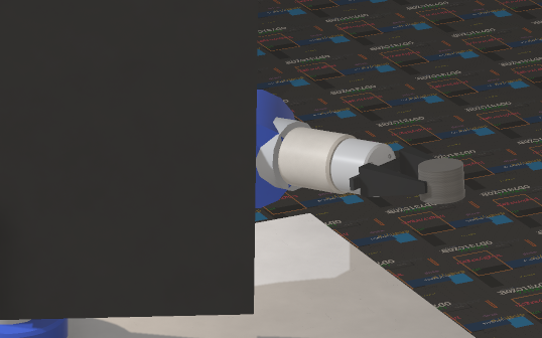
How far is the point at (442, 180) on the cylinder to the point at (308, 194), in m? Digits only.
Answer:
3.02
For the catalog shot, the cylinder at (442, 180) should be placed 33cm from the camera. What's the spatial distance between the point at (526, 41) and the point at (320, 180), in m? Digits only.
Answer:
3.89
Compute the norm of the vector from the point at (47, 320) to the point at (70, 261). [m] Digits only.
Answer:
0.31
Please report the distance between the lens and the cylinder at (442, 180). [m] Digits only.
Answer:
3.42
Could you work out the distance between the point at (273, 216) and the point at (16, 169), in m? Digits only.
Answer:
3.17
